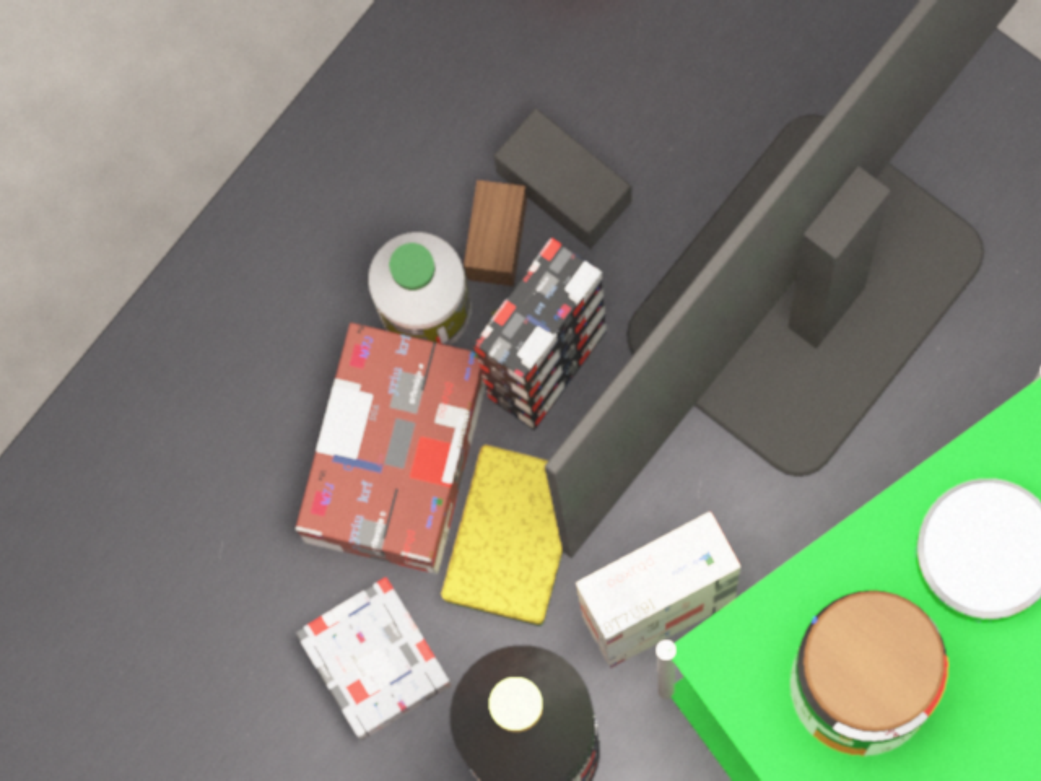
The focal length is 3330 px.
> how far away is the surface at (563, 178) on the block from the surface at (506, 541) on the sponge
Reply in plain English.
Measured in 3D, the distance from the surface at (506, 541) on the sponge to the surface at (563, 178) on the block is 0.8 feet.
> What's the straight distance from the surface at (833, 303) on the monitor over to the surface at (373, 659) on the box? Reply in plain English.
In the real scene, the surface at (833, 303) on the monitor and the surface at (373, 659) on the box are separated by 1.3 feet, point to point.
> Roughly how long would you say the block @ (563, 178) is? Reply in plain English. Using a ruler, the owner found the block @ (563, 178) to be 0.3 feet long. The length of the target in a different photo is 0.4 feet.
Along its longest axis, the block @ (563, 178) measures 0.3 feet.
